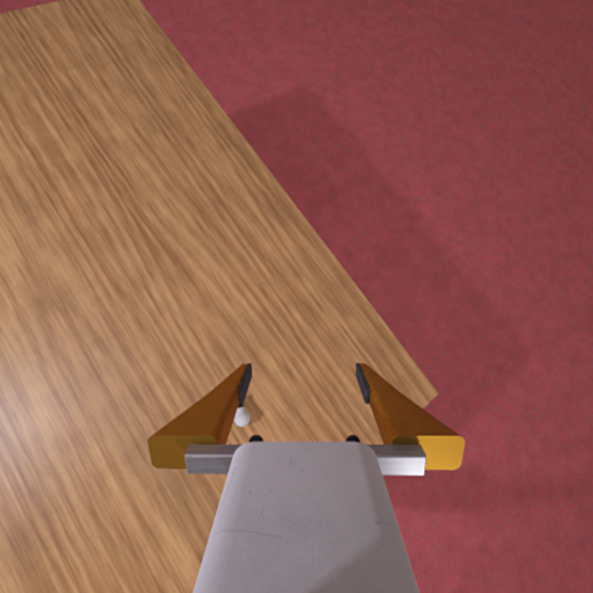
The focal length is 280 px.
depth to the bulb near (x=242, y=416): 410 mm
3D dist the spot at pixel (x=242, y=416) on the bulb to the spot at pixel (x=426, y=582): 1125 mm
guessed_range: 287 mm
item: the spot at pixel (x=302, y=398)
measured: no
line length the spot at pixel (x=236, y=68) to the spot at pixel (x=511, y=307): 1836 mm
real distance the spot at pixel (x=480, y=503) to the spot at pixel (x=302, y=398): 1122 mm
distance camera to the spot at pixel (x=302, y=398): 451 mm
